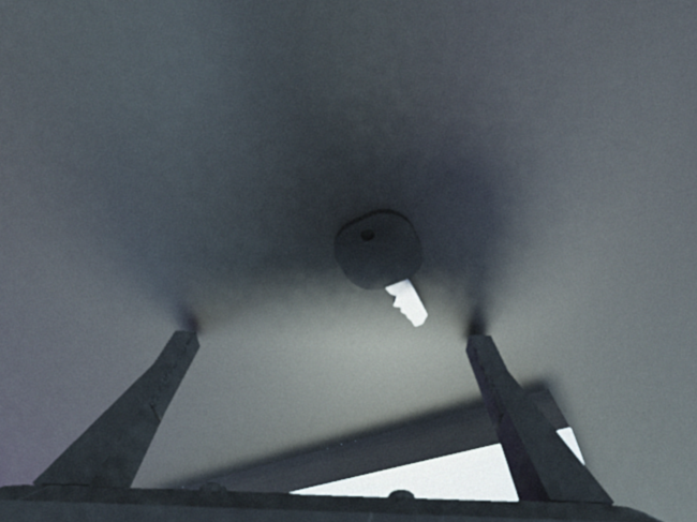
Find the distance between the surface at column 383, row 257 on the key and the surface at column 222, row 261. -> ~51 mm
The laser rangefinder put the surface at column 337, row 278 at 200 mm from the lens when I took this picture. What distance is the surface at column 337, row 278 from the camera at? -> 200 mm
